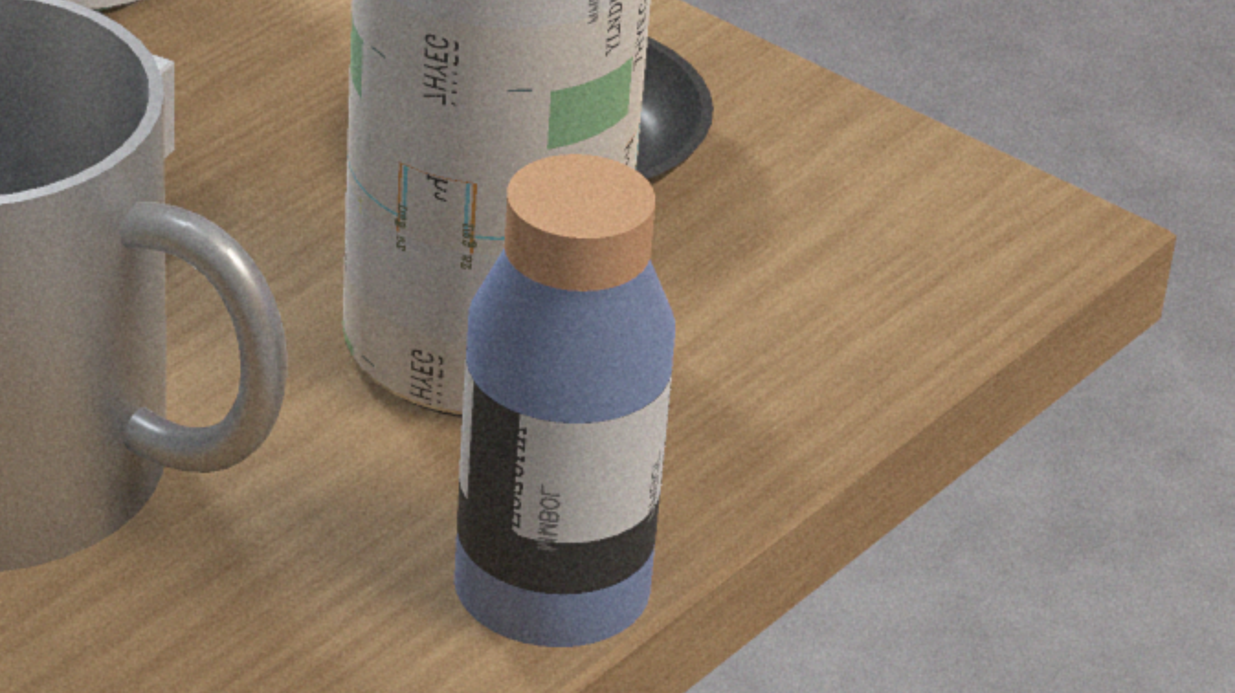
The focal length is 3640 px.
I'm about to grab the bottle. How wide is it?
around 4.2 cm

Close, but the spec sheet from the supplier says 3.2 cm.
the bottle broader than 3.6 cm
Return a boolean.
false

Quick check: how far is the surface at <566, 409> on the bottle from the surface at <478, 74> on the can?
around 6.4 cm

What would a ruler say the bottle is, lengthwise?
around 8.4 cm

